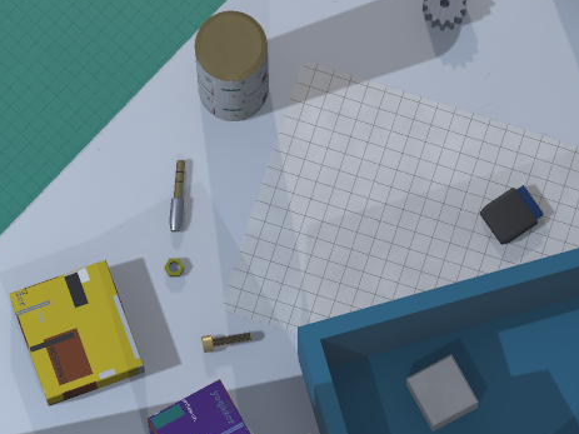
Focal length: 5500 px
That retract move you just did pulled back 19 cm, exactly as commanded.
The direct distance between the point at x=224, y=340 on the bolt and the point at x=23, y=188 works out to 83 cm.
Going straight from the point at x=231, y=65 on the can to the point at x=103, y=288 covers 20 cm.
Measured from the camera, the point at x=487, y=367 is 409 cm away.
